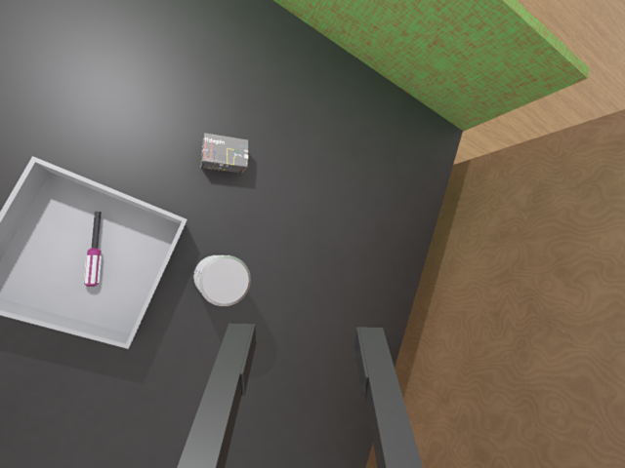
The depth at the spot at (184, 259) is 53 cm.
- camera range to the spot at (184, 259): 53 cm.
